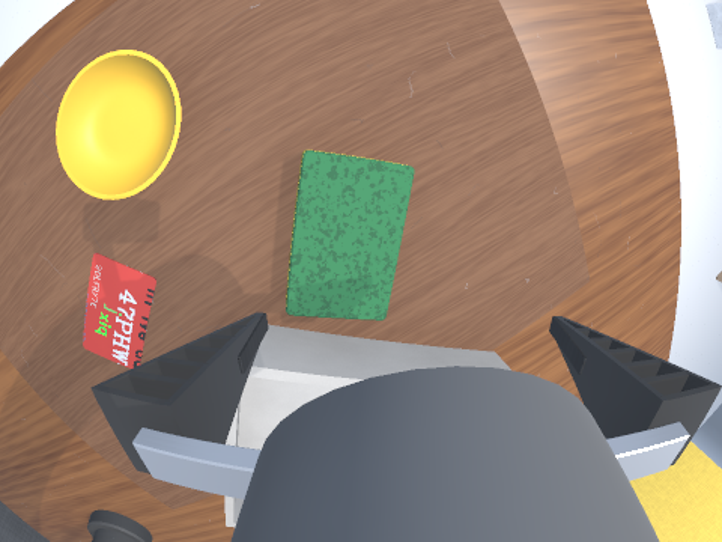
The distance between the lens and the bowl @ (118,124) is 18 centimeters.
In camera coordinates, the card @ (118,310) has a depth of 22.4 centimeters.
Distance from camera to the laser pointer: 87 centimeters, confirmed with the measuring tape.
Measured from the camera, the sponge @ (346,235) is 21 centimeters away.
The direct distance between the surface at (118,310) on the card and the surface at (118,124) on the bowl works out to 13.2 centimeters.
